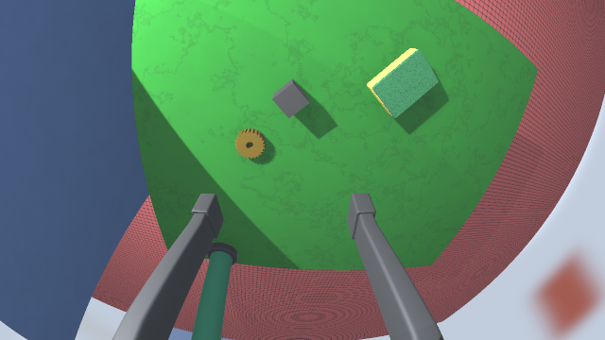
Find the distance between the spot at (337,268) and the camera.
About 0.653 meters

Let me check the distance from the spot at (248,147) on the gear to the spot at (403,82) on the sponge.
About 0.296 meters

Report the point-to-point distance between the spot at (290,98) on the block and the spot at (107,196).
About 0.618 meters

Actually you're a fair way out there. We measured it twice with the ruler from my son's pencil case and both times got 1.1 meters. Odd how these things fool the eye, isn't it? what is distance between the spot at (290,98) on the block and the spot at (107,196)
1.1 meters

